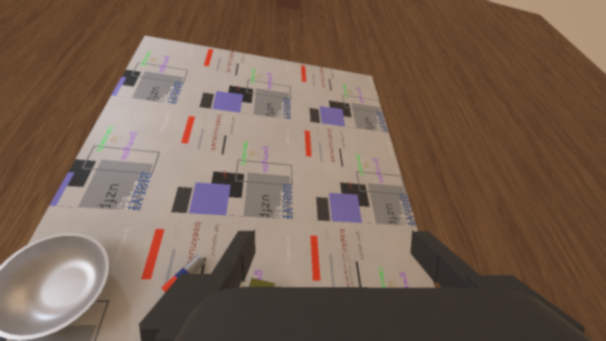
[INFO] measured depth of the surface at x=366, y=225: 403 mm
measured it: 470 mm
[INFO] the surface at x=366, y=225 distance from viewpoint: 470 mm
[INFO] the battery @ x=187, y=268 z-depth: 353 mm
